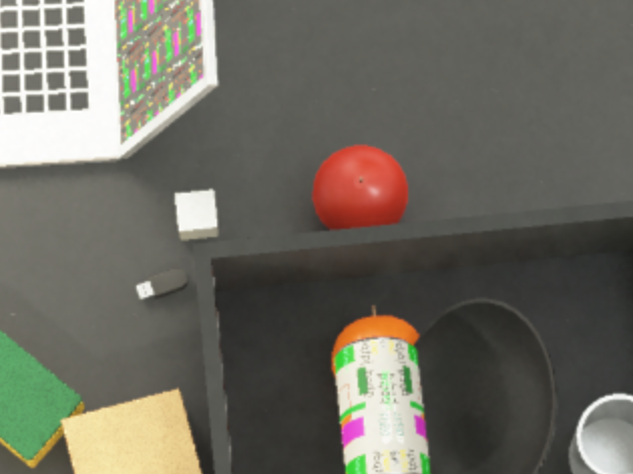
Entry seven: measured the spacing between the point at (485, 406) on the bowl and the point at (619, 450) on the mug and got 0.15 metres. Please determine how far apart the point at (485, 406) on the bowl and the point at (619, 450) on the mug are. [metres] 0.15
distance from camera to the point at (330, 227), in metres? 2.74
